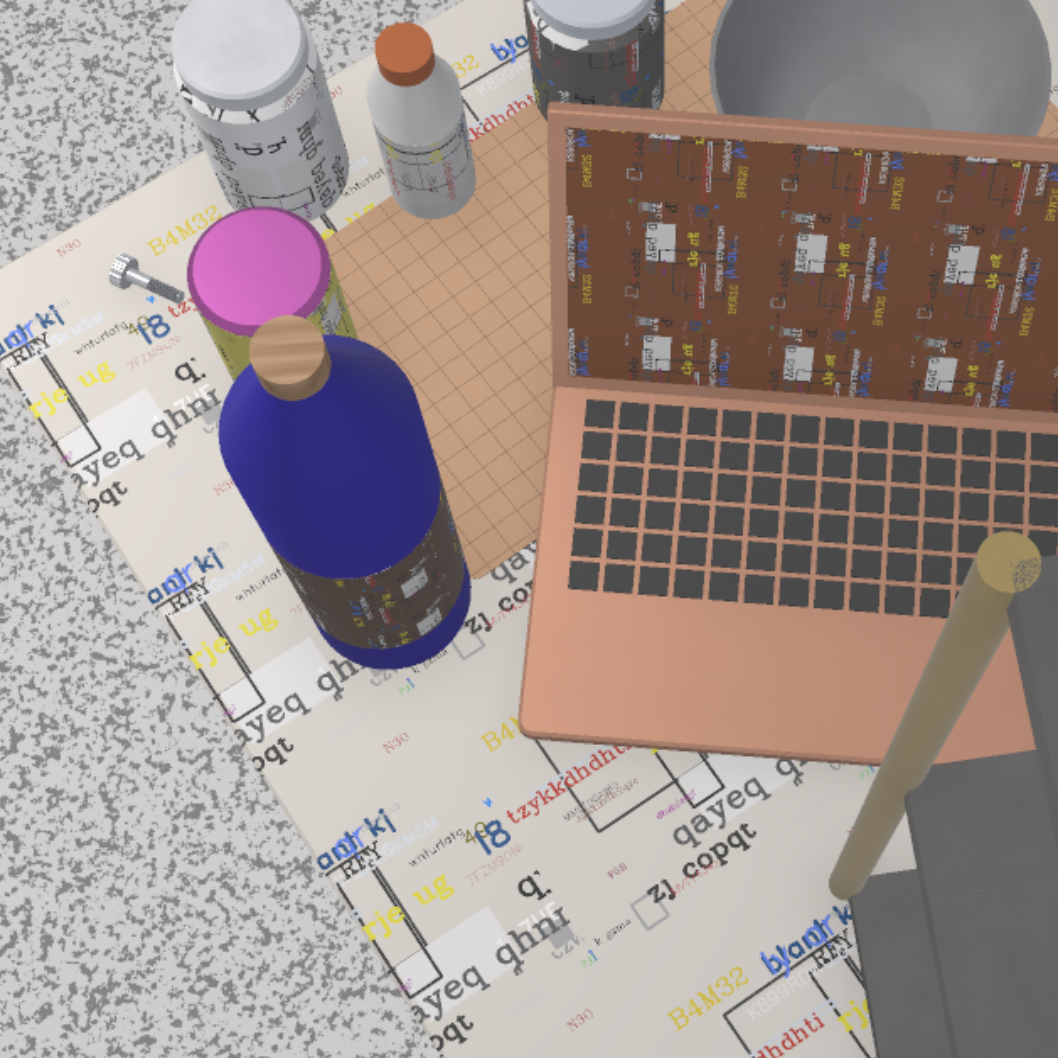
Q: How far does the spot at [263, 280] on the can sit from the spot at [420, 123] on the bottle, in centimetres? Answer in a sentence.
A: That's roughly 12.4cm.
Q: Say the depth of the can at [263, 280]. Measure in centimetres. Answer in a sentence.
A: The camera is 102.1cm from the can at [263, 280].
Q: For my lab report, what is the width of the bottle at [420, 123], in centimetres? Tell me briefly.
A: roughly 4.8cm
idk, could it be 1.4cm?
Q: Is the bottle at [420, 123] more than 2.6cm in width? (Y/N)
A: Y
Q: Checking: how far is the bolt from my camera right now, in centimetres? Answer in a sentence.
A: Its depth is about 112.9cm.
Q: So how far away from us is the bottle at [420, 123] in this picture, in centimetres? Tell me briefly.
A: Roughly 105.9cm from the viewpoint.
